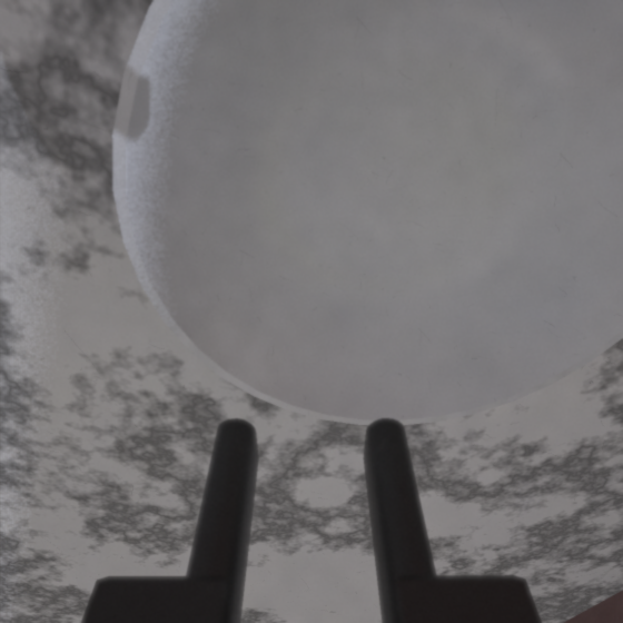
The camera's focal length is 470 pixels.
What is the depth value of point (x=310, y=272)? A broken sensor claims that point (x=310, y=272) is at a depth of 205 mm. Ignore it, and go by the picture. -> It's about 171 mm away.
